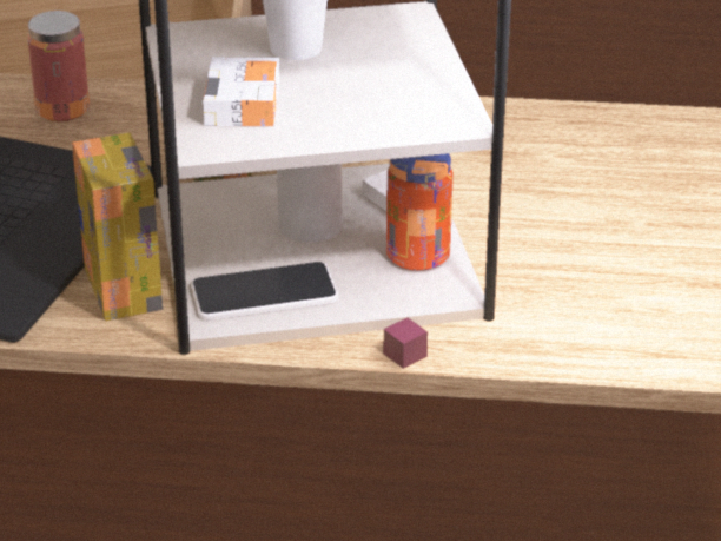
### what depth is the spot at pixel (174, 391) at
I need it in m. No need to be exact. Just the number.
3.2

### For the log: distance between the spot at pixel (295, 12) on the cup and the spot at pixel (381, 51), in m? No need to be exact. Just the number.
0.1

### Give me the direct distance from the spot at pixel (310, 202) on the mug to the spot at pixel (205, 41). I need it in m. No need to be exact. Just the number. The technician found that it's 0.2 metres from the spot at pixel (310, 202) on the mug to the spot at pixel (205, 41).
0.2

